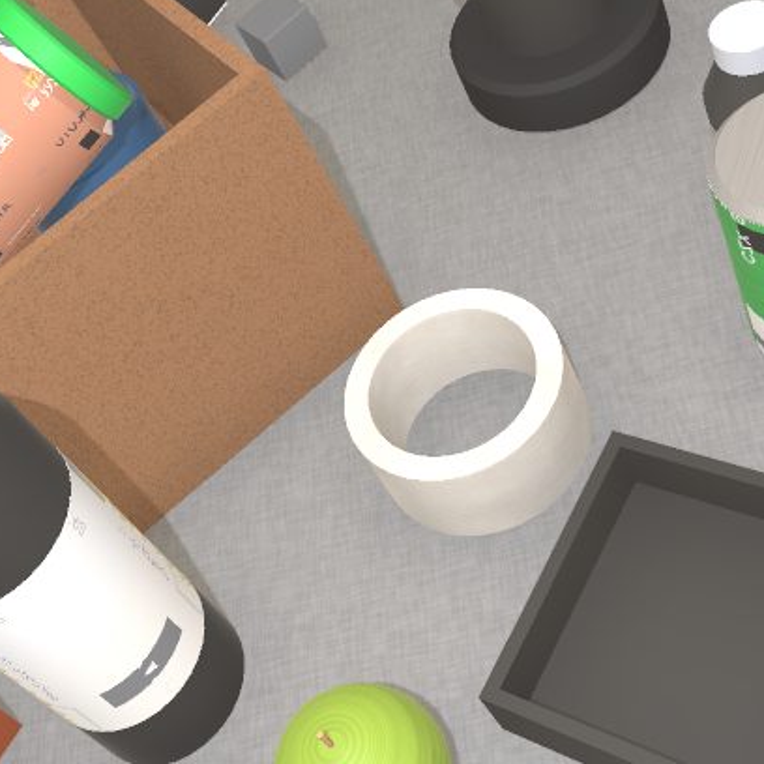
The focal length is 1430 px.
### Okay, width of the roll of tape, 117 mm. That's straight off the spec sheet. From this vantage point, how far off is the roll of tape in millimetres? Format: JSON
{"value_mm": 818}

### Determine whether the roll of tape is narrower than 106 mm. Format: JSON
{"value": false}

